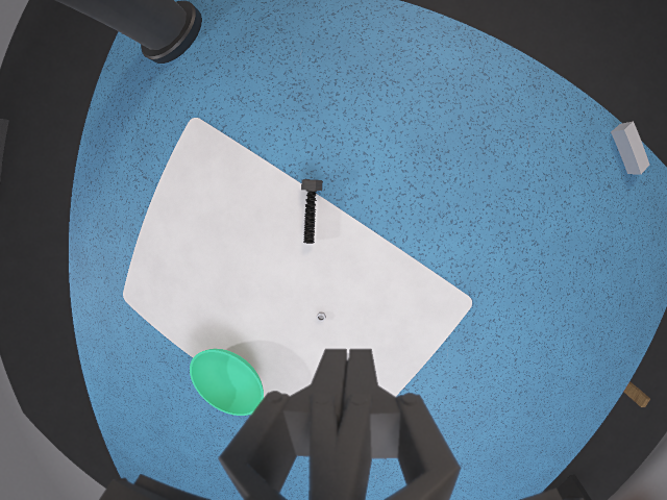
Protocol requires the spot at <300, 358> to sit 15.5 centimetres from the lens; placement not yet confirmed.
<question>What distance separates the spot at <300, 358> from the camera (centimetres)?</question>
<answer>about 33.7 centimetres</answer>
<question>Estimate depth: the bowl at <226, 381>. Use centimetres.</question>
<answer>about 35.4 centimetres</answer>
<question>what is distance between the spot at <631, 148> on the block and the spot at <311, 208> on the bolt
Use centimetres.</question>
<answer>about 41.7 centimetres</answer>
